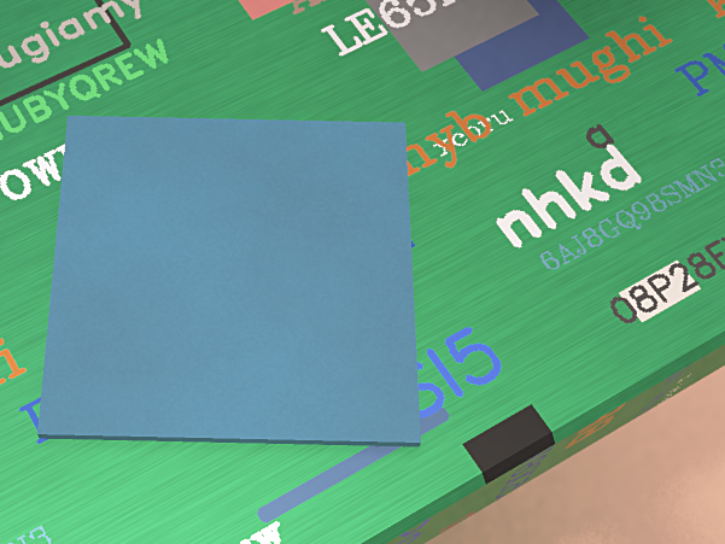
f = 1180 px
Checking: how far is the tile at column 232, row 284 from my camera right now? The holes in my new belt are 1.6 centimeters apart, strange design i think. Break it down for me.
Actual span ~ 7.2 cm
Edges: (52, 277), (412, 284)
Apparent span = sqrt((412 - 52)**2 + (284 - 277)**2) = 360 px
Distance from the camera = focal length * actual span / apparent span = 1180 * 7.2 / 360 = 23.6 cm
